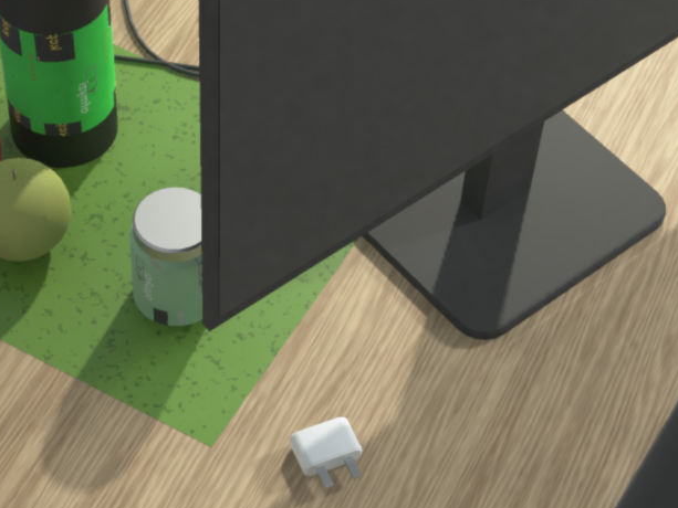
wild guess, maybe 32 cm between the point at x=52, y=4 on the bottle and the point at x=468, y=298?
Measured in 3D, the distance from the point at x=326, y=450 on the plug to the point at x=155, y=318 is 18 cm.
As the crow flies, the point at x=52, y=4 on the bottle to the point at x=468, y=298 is 39 cm.
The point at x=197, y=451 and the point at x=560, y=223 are 35 cm apart.
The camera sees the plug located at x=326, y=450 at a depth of 134 cm.
